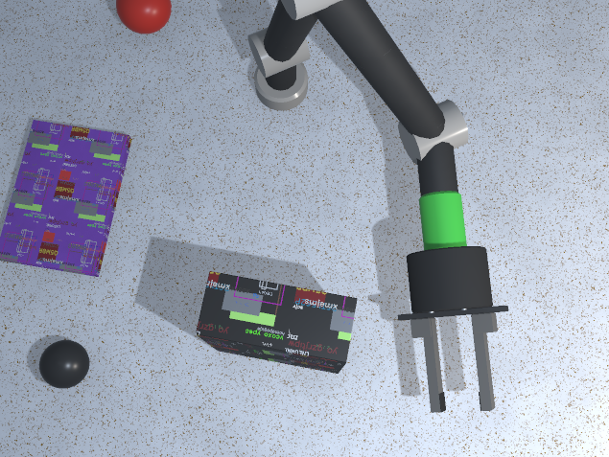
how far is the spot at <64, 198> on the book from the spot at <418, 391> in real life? 50.3 centimeters.
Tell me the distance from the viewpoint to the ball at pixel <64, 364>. 82.9 centimeters.
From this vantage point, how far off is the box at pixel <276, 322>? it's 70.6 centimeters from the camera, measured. 70.6 centimeters.
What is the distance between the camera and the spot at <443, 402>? 75.9 centimeters.
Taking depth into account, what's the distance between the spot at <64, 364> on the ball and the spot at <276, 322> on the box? 28.3 centimeters.
